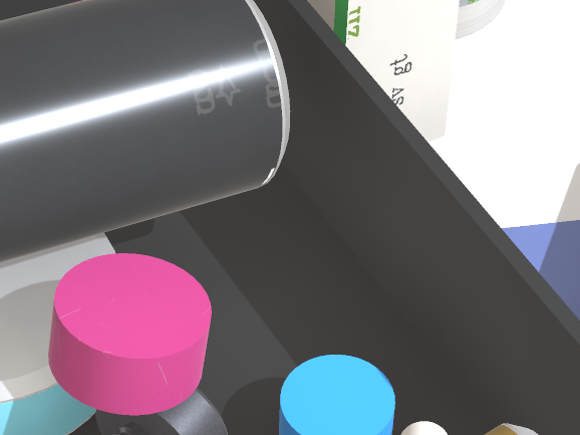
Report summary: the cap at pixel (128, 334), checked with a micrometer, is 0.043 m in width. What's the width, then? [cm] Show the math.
Physical size ~ 4.3 cm, as given
No estimate is needed, so the answer is 4.3 cm.
